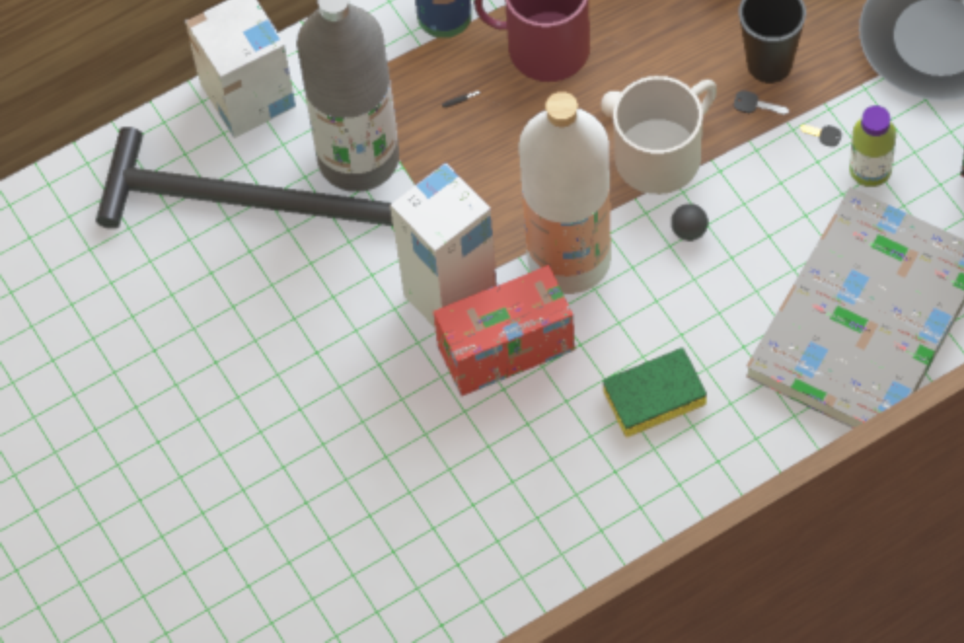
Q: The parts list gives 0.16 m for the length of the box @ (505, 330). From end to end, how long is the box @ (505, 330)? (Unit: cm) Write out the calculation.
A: Actual size ≈ 16.0 cm (from the question)
There's nothing to calculate: the length is 16.0 cm.
